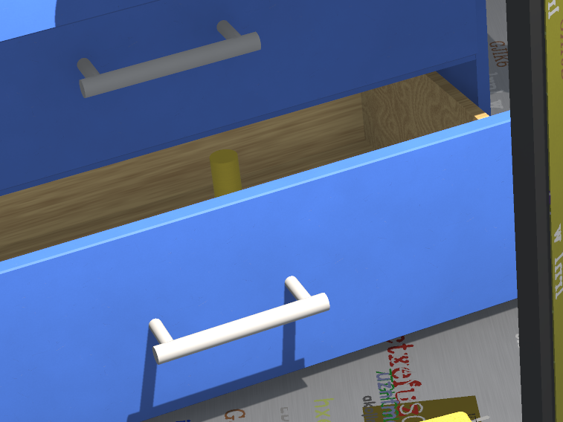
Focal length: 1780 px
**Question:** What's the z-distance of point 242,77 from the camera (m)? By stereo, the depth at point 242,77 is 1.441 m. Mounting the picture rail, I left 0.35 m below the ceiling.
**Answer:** 1.441

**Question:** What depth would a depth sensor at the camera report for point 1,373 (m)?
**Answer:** 1.37

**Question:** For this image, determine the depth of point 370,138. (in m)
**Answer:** 1.791

